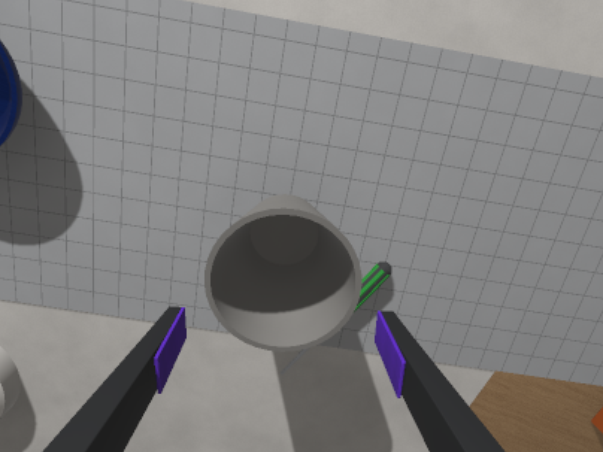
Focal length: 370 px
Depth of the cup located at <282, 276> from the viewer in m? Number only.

0.25

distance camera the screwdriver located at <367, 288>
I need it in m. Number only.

0.263

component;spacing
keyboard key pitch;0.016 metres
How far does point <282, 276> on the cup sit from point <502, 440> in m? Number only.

1.712

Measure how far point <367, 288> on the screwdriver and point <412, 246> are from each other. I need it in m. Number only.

0.044

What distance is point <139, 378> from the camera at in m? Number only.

0.095

